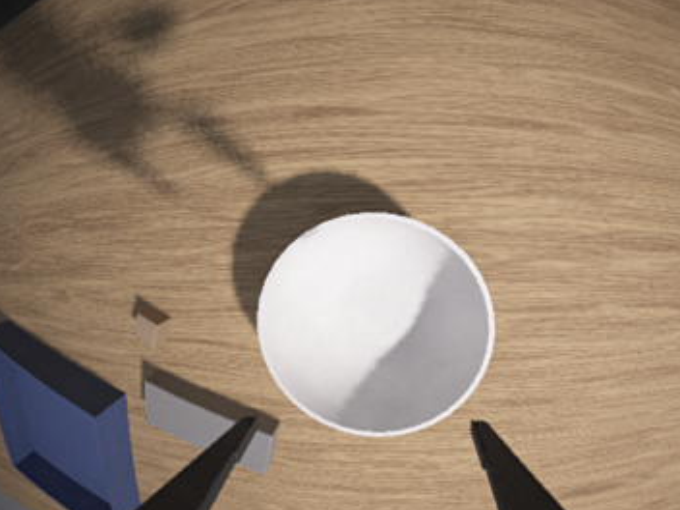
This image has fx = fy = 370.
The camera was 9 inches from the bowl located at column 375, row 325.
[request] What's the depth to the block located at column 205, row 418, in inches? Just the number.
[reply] 10
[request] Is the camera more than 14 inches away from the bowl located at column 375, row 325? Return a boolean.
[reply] False
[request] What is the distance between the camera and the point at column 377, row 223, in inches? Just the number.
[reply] 7
